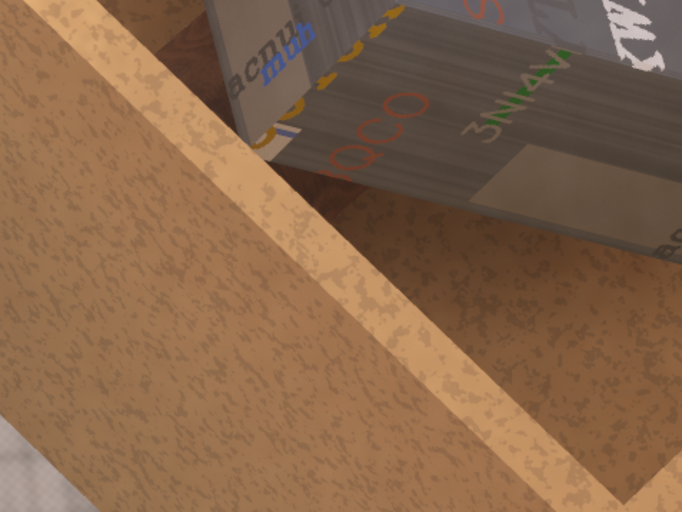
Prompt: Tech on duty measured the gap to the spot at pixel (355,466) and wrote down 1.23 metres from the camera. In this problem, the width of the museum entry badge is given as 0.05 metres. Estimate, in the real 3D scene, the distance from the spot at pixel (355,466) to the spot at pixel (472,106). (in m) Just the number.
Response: 0.07

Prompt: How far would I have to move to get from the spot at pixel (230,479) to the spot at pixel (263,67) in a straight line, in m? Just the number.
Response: 0.07

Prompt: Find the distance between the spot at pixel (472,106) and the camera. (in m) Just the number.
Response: 1.27

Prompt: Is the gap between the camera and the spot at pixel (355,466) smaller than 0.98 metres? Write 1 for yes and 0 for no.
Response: 0

